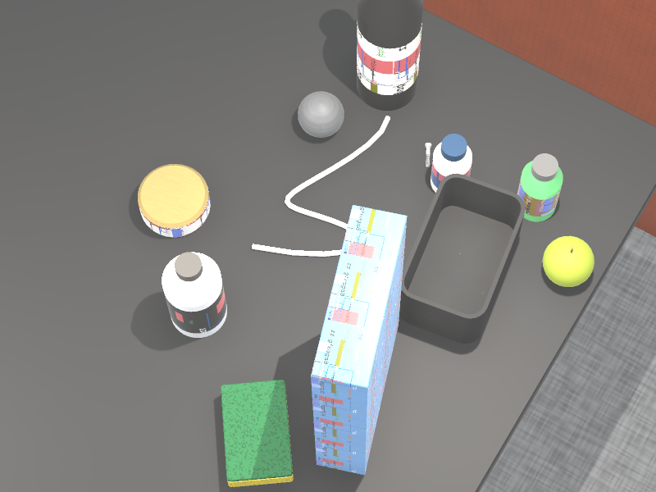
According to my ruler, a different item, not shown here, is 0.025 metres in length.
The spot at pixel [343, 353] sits 1.56 metres from the camera.
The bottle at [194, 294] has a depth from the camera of 1.8 metres.
